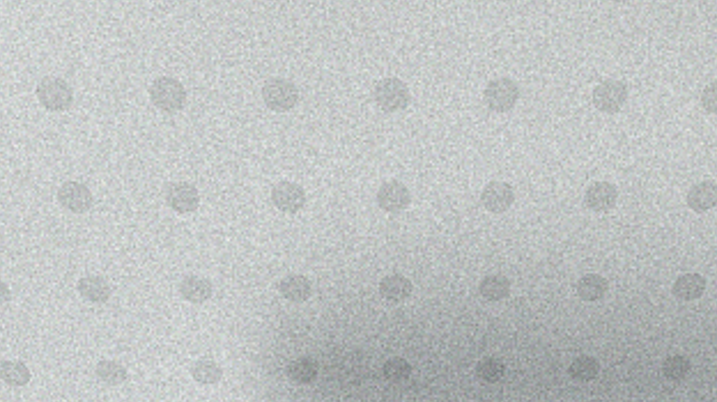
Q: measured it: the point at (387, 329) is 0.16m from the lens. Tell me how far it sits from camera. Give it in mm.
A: 160
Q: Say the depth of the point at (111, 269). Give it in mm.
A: 159
